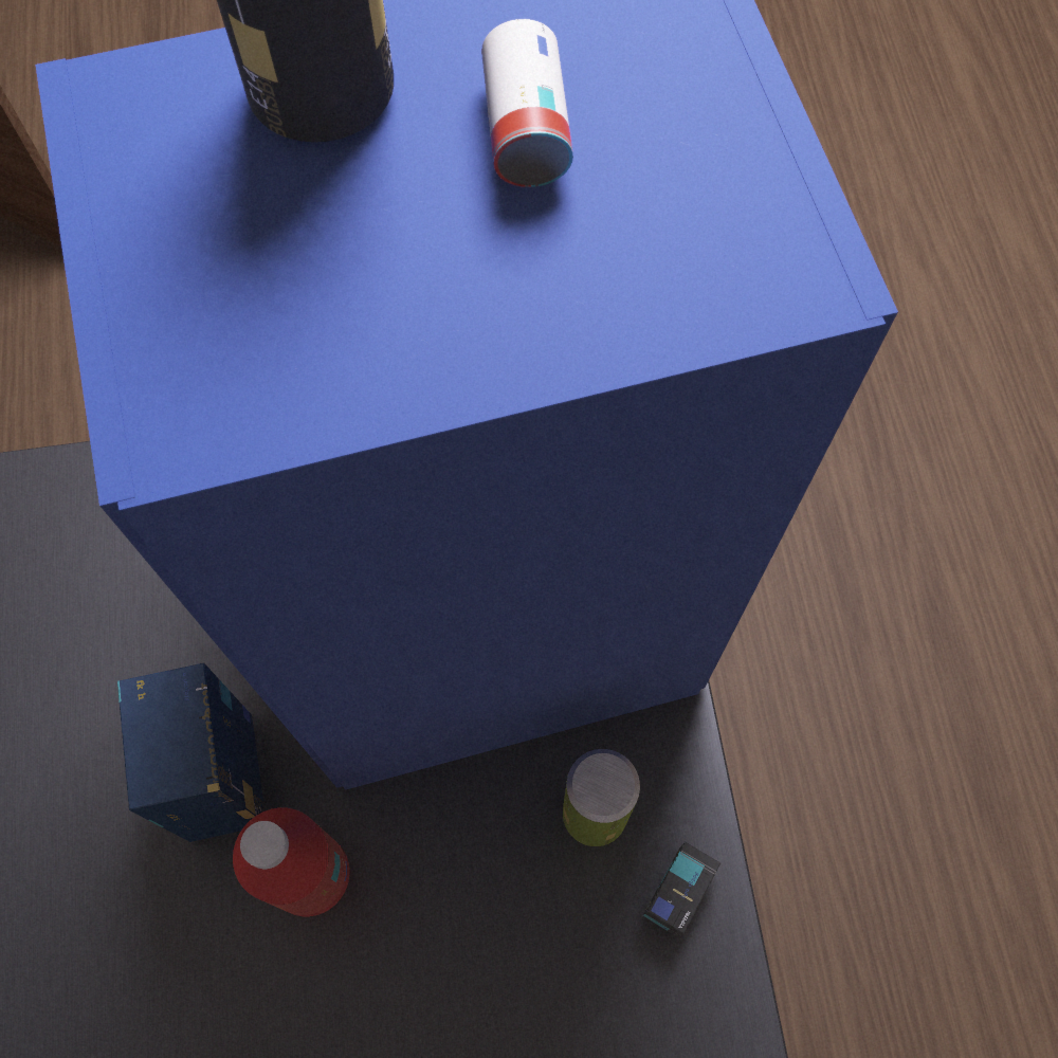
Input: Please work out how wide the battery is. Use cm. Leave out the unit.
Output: 3.2
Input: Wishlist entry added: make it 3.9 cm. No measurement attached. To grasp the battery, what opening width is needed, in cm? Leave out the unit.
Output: 3.2
